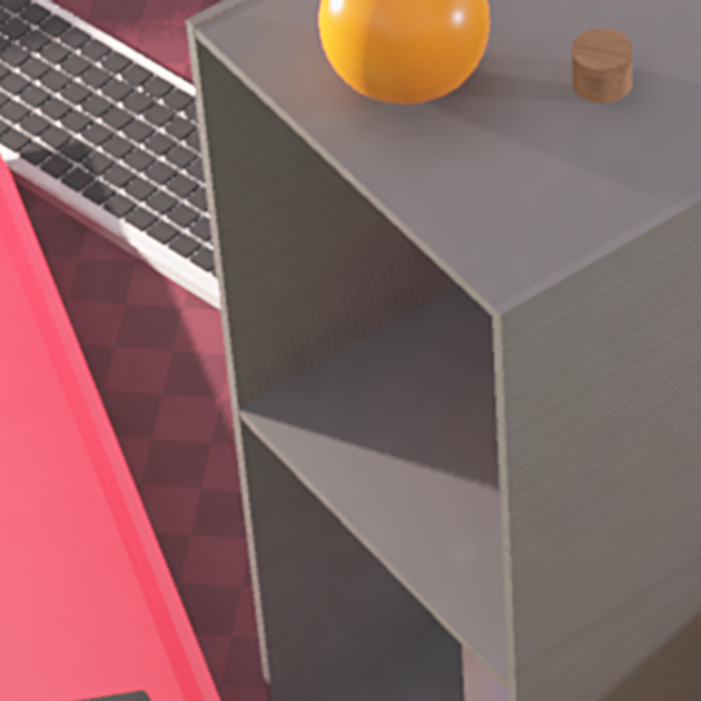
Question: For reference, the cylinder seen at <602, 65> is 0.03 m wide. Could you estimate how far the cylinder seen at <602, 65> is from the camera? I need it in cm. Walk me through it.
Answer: Physical span = 3.0 cm, as given
Edge pixels: (572, 65), (631, 65)
Apparent span = 631 − 572 = 59 px
Focal length ≈ 3920 px
Distance = focal length × physical span ÷ apparent span = 3920 × 3.0 ÷ 59 = 199.3 cm
